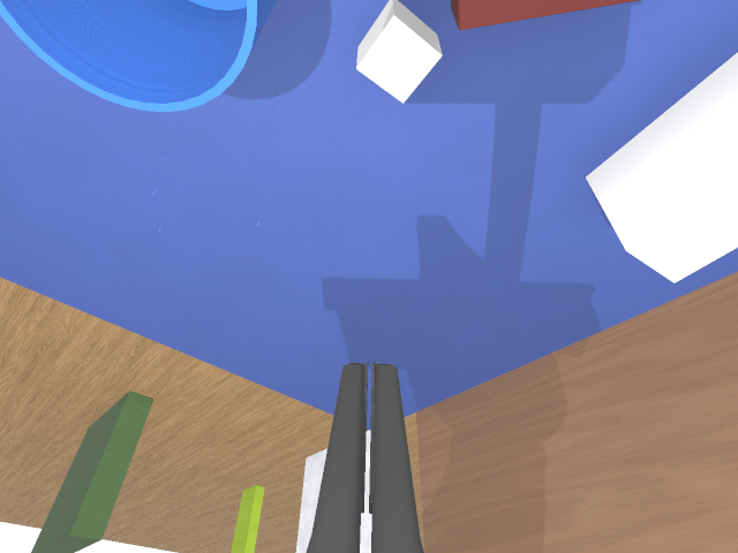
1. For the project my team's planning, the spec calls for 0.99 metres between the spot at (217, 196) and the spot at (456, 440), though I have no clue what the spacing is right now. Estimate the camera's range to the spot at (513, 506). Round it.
0.5 metres
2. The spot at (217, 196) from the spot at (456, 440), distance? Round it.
0.47 metres
